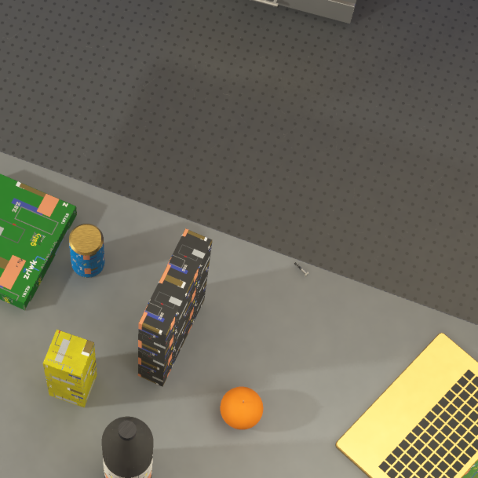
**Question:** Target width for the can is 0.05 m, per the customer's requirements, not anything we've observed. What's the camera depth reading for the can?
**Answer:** ~2.52 m

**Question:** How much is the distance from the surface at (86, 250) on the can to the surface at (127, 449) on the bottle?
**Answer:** ~0.45 m

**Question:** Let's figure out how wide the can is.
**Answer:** ~0.06 m

